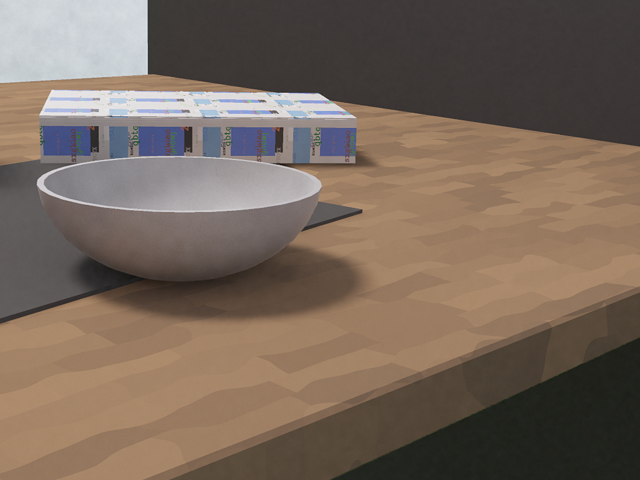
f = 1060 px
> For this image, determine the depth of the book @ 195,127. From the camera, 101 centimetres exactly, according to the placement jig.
101 centimetres.
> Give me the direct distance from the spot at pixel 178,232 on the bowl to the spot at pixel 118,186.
Approx. 16 centimetres.
